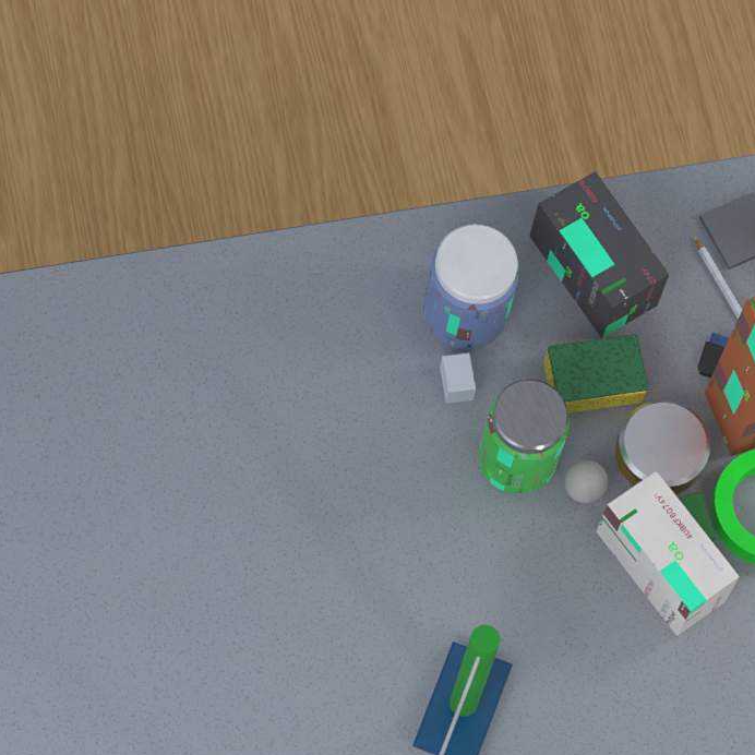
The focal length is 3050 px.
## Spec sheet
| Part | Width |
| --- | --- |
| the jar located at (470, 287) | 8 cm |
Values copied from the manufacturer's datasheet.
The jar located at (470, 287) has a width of 8 cm.
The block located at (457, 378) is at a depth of 284 cm.
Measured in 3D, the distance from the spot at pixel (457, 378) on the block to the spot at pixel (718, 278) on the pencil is 28 cm.
